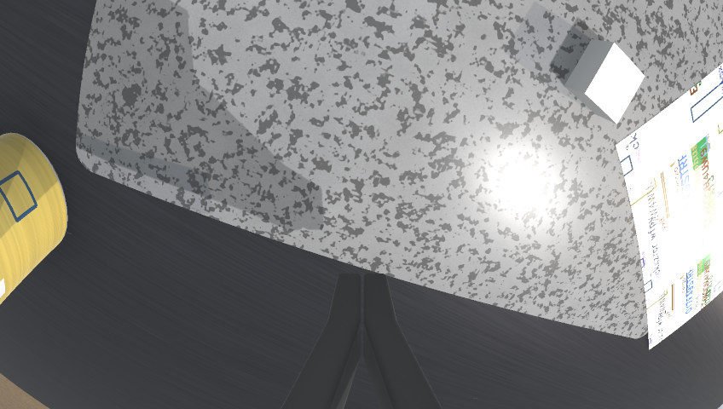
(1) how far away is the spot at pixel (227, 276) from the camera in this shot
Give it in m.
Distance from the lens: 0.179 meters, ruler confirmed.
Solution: 0.179 meters
